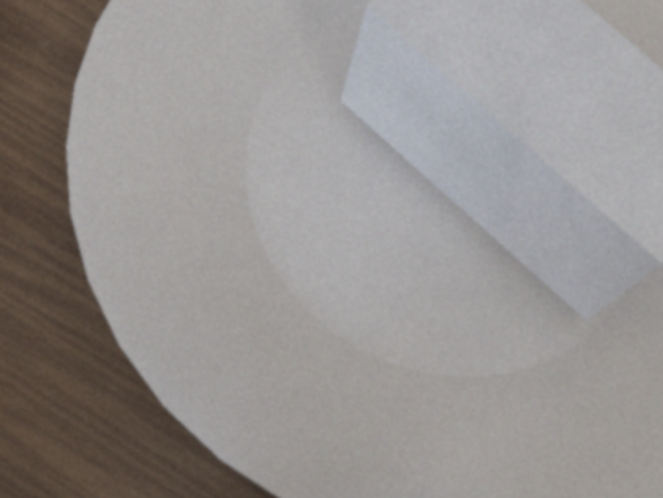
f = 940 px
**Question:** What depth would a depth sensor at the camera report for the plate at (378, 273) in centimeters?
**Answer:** About 20.3cm.

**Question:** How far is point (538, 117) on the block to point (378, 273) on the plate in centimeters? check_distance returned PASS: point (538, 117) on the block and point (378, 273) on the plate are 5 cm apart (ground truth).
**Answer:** 5cm.

